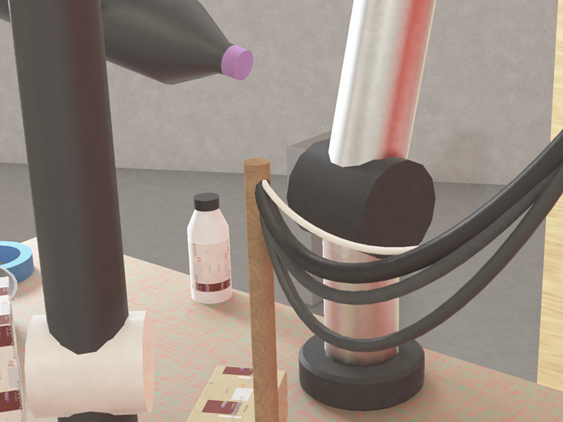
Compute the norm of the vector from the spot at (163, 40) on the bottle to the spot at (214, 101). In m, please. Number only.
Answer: 3.689
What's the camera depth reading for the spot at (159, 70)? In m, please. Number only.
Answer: 1.039
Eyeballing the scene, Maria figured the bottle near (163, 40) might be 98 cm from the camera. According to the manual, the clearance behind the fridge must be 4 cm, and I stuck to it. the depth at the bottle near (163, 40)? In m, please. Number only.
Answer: 1.022
